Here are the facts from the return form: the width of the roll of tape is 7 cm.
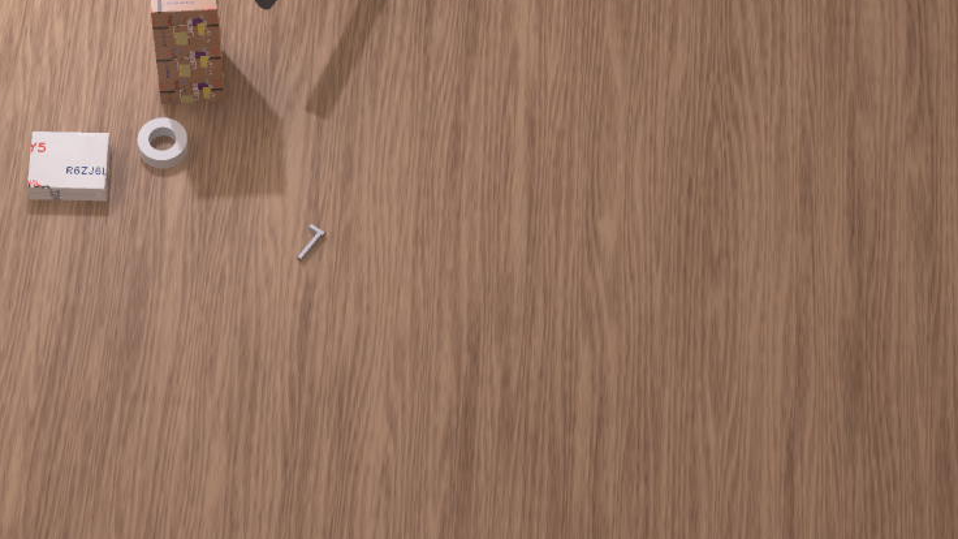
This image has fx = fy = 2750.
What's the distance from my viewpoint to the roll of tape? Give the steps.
True size ≈ 7.0 cm, as given
Opposite edges: (138, 142), (186, 142)
Apparent size = 186 - 138 = 48 px
Depth = focal length * true size / apparent size = 2750 * 7.0 / 48 = 401.0 cm
